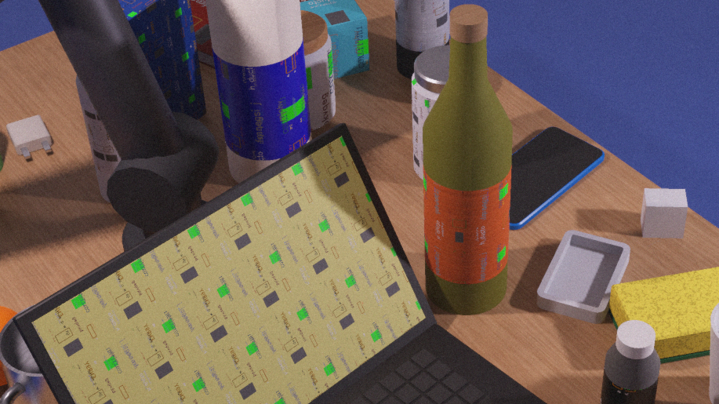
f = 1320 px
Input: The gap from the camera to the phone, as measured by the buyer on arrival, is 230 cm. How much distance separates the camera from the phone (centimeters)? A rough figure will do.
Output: 230
